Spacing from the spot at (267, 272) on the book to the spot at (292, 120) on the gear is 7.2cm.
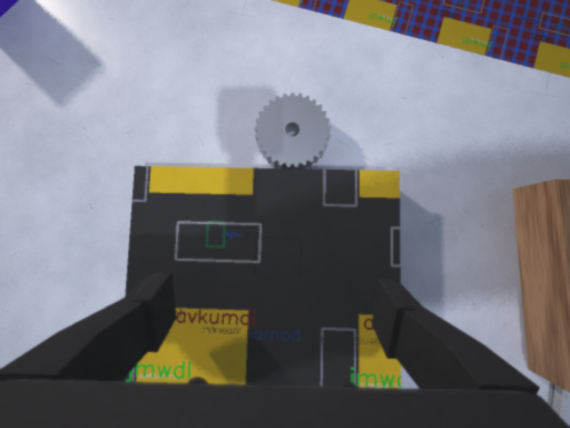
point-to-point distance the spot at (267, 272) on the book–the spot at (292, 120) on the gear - 7.2cm
